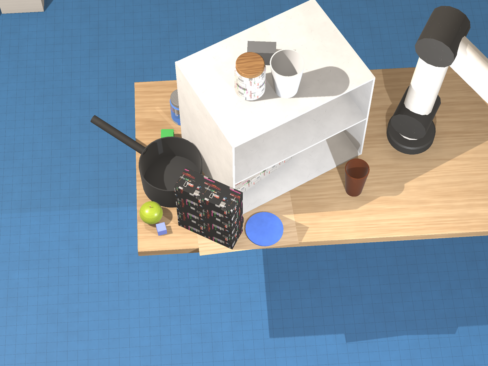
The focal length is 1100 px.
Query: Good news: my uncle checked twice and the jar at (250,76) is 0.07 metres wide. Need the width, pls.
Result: 0.07 metres
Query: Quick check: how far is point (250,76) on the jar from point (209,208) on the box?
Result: 0.35 metres
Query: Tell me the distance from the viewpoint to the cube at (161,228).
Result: 2.8 metres
